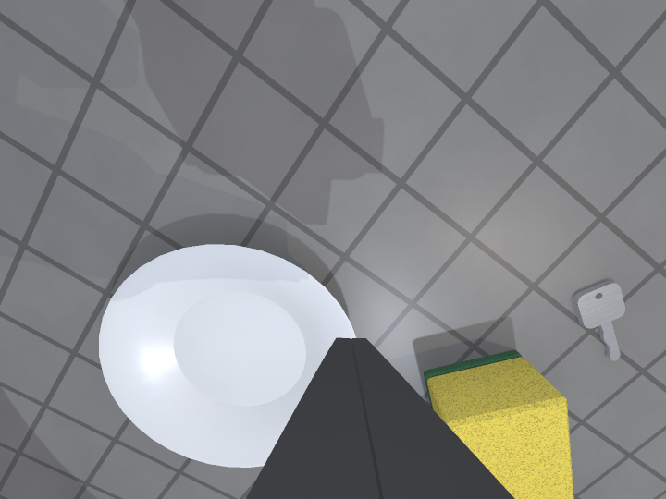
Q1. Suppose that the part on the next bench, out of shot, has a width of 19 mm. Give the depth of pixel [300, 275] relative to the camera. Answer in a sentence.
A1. It's roughly 141 mm from the lens.

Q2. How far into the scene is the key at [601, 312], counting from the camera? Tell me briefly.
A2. About 164 mm from the camera.

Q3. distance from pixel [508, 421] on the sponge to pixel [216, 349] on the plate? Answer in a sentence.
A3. I get 164 mm.

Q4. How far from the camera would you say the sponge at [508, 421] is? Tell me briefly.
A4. Roughly 138 mm from the viewpoint.

